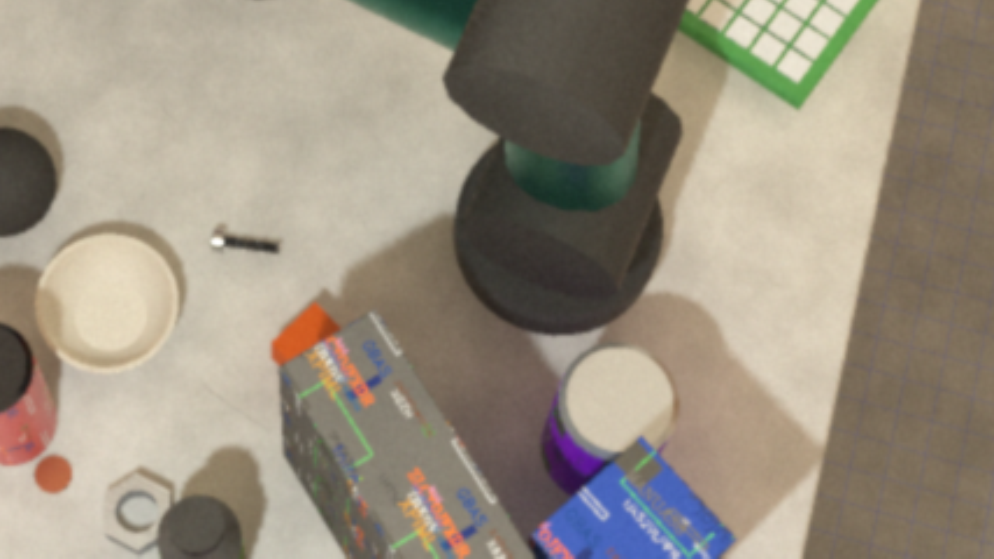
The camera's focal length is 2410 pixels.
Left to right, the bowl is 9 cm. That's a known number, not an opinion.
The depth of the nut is 150 cm.
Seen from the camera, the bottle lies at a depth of 137 cm.
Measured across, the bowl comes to 9 cm.
